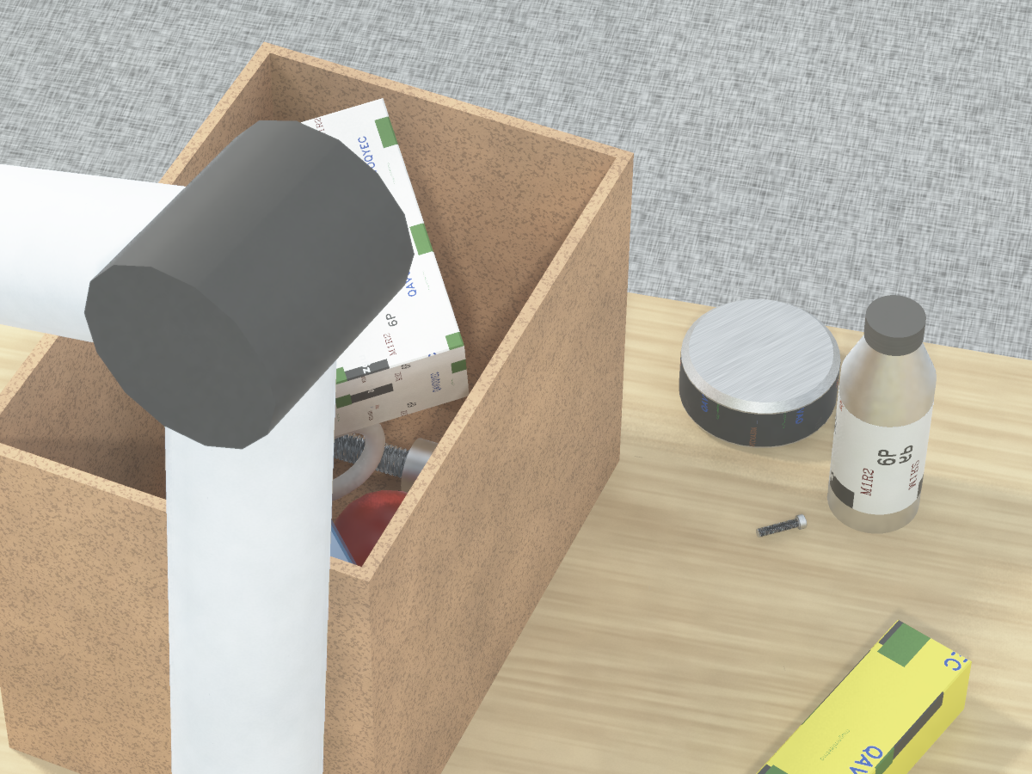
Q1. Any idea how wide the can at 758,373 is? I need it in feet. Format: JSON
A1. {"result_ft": 0.3}

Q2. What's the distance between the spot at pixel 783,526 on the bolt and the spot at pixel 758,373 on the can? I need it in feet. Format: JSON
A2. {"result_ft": 0.3}

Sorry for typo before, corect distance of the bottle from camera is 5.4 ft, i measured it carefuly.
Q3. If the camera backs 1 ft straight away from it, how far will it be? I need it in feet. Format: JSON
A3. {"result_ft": 6.4}

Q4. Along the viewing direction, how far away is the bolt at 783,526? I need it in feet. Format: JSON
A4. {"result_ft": 5.6}

